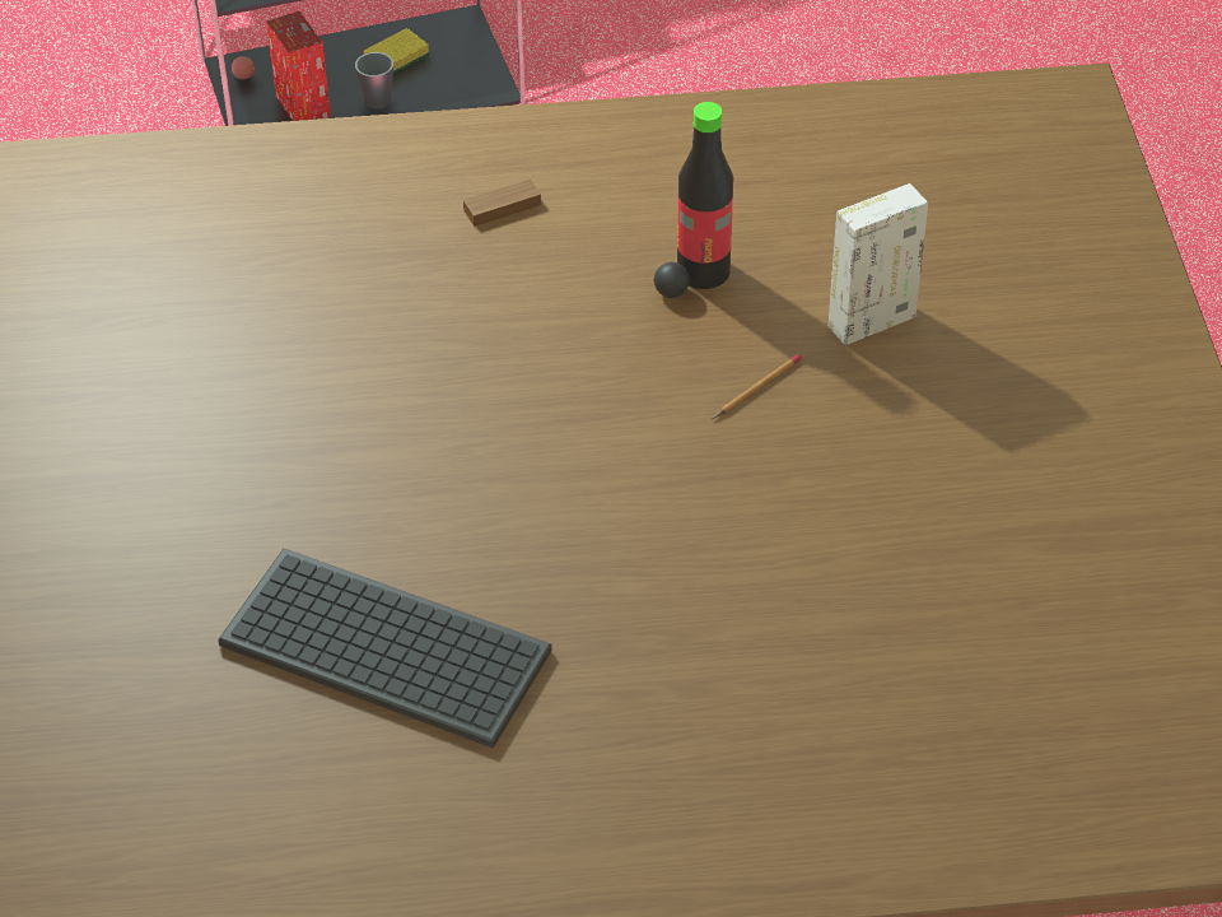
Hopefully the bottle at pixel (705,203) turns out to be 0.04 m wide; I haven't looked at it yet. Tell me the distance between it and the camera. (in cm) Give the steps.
Physical size ≈ 5.8 cm
Opposite edges: (679, 195), (732, 195)
Apparent size = 732 - 679 = 53 px
Focal length ≈ 2570 px
Distance = focal length × physical size / apparent size = 2570 × 5.8 / 53 = 281.2 cm
